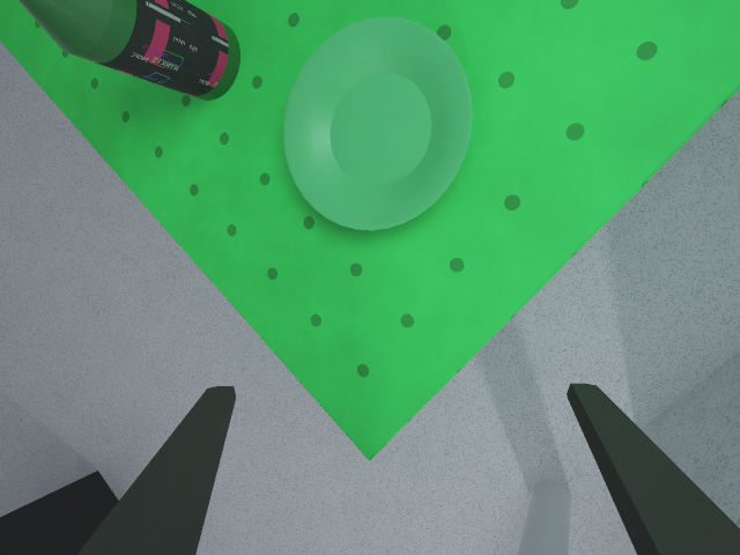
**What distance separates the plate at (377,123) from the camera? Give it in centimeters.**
35.1

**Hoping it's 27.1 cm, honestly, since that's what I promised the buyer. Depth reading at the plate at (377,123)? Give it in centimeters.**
35.1

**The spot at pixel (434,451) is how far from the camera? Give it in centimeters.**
119.8

